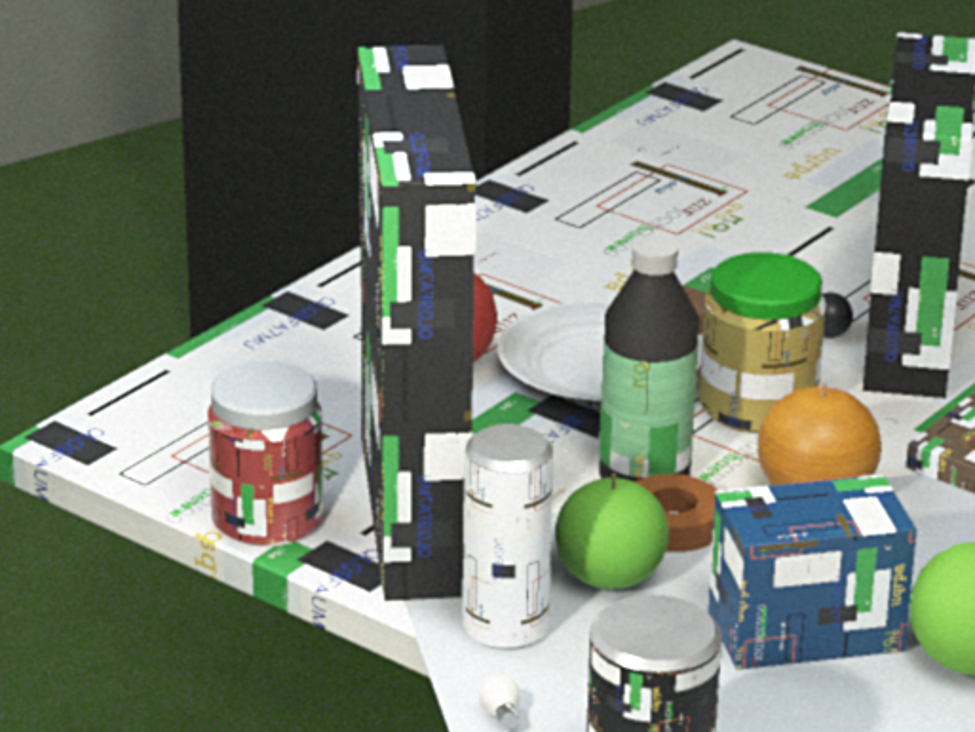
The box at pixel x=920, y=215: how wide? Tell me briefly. Somewhere near 0.06 meters.
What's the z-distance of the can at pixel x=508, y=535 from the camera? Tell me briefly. 1.86 meters.
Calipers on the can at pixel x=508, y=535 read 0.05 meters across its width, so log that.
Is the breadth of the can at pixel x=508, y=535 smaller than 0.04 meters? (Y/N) N
